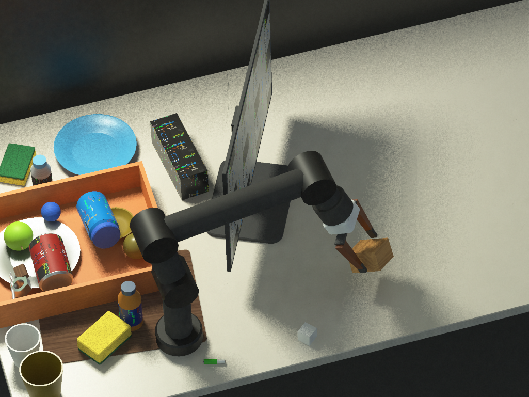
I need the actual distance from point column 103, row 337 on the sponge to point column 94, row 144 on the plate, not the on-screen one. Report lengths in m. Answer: My estimate is 0.57 m.
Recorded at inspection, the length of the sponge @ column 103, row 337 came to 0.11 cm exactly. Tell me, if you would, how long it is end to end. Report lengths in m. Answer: 0.11 cm can't be right. It looks like about 0.11 m.
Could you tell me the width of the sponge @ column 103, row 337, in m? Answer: Around 0.07 m across.
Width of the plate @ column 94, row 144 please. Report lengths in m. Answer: Roughly 0.18 m.
